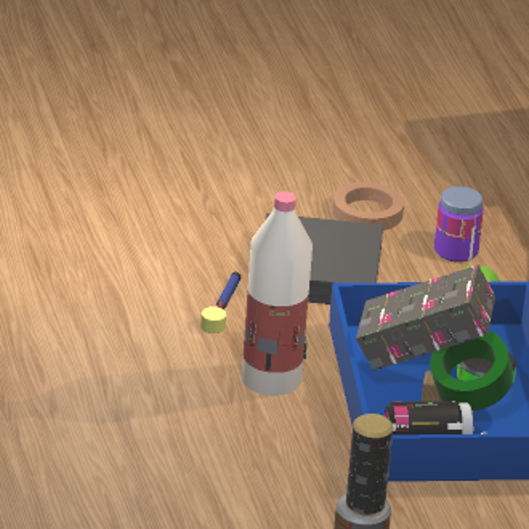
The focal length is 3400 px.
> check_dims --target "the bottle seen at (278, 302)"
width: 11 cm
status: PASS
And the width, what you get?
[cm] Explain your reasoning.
Physical span ≈ 11.0 cm (your figure)
There's nothing to calculate: the width is 11.0 cm.
